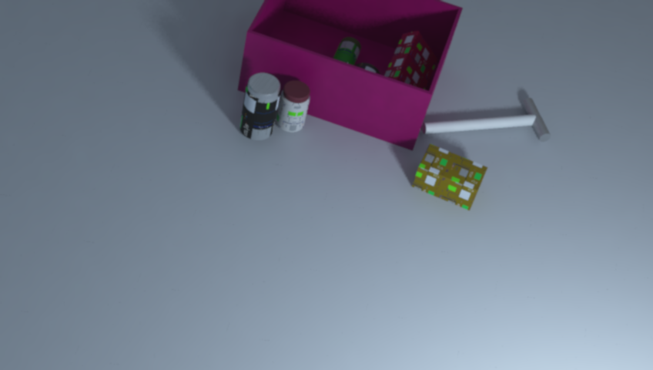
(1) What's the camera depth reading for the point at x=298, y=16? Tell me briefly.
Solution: The camera sees the point at x=298, y=16 at a depth of 2.72 m.
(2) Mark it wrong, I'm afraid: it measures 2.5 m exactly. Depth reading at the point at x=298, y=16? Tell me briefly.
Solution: Relative to the camera, the point at x=298, y=16 sits at a depth of 2.5 m.
